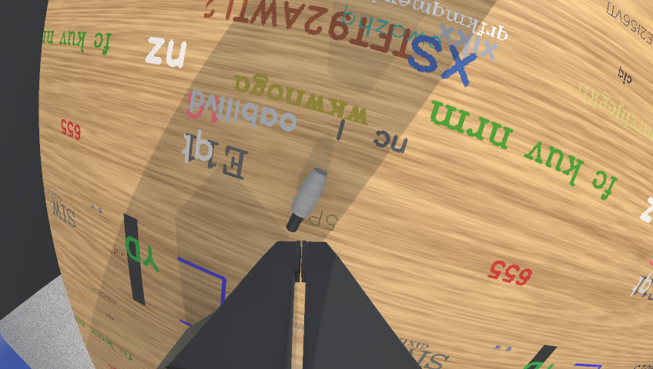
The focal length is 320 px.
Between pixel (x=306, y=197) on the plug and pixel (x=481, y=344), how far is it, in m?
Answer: about 0.137 meters
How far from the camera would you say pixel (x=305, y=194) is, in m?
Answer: about 0.136 meters
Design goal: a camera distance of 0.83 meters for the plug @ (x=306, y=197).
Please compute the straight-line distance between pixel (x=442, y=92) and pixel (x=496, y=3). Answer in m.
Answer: about 0.047 meters
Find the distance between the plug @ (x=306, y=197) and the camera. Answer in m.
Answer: about 0.136 meters
